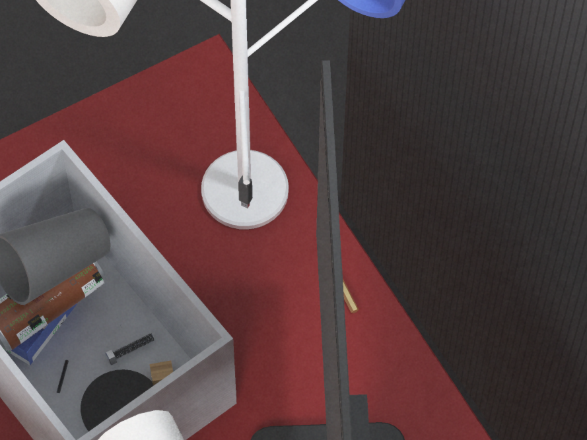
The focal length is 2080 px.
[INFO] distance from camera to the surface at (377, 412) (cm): 227
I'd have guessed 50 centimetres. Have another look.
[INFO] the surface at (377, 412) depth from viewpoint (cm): 227
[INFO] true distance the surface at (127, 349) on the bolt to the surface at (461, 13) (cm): 52
